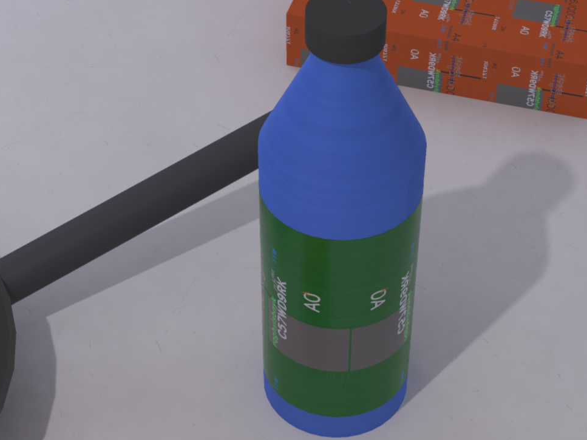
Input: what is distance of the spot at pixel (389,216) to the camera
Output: It's roughly 56.9 centimetres from the lens.
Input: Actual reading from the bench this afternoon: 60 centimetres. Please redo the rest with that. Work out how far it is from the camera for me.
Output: Depth: 60 centimetres.
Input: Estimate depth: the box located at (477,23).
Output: The depth is 86 centimetres.
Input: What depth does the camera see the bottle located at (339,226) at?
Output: 59.6 centimetres.
